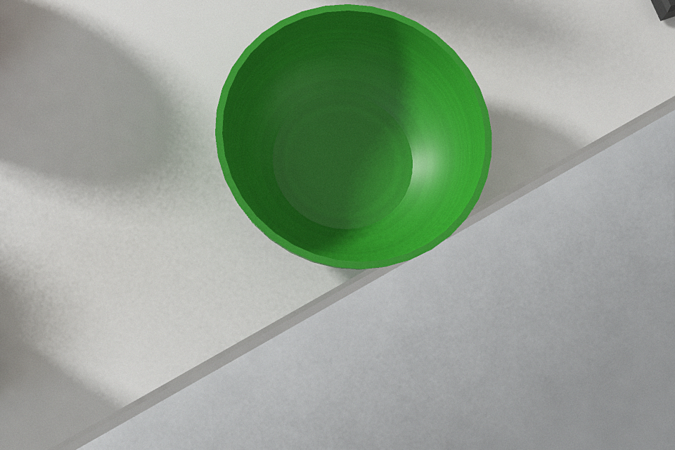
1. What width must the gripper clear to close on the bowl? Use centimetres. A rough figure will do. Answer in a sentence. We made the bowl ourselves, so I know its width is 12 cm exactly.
The physical width of the bowl comes out to 12 cm.
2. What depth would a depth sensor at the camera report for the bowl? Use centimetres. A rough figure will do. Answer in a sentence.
The distance from the camera to the bowl is 72 cm.
